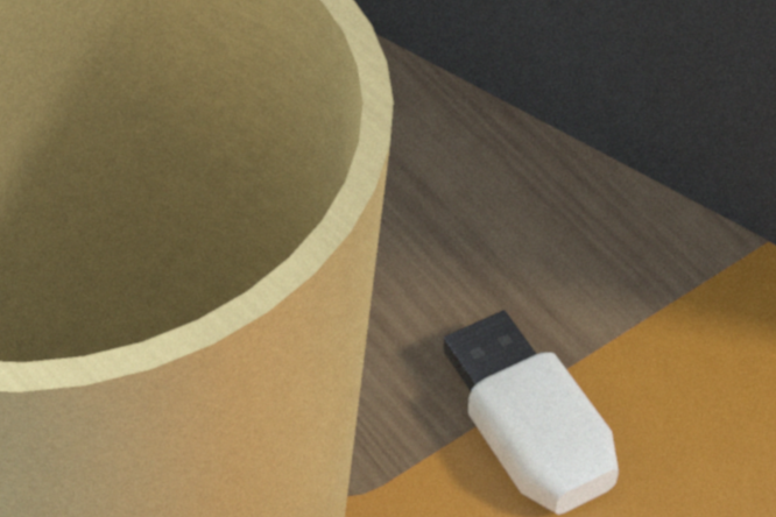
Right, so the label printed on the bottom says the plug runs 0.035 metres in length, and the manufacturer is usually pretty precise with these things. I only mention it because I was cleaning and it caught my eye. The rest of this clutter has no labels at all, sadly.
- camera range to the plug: 0.223 metres
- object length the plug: 0.035 metres
